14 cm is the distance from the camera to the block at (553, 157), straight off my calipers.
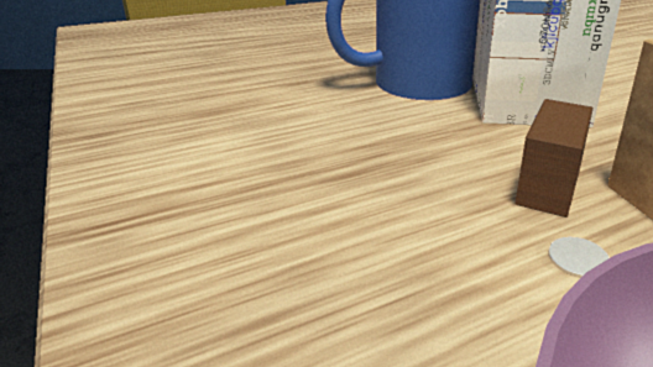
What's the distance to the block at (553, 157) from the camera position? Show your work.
Depth = 14.0 cm (as stated)
So the depth is 14.0 cm.
